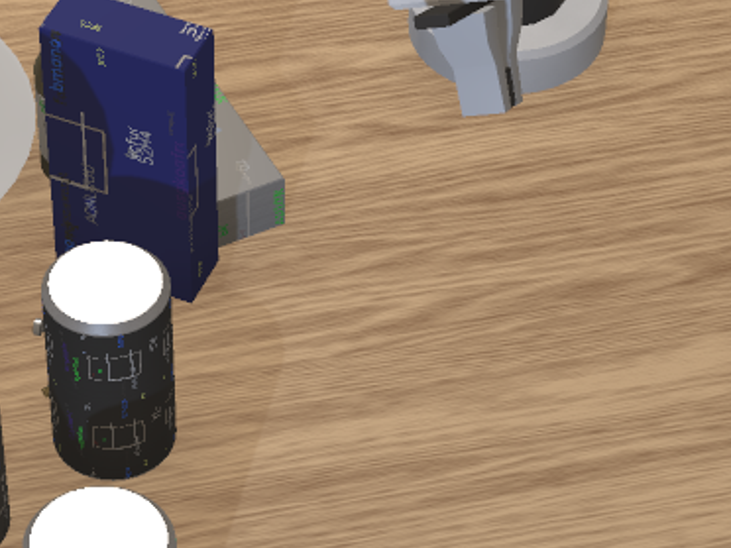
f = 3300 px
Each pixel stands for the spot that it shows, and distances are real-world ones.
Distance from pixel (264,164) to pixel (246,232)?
Approximately 0.04 meters.
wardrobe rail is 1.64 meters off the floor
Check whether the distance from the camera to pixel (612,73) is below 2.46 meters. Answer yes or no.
Yes.
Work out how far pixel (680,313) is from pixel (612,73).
Approximately 0.19 meters.
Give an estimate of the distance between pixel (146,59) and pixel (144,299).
Approximately 0.13 meters.
